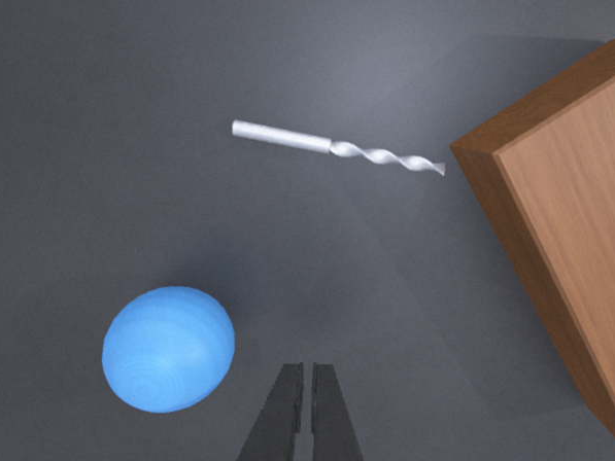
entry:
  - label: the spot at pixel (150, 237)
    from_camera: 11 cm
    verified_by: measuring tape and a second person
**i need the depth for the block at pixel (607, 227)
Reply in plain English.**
7.5 cm.

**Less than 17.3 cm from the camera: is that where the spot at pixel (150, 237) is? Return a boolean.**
True

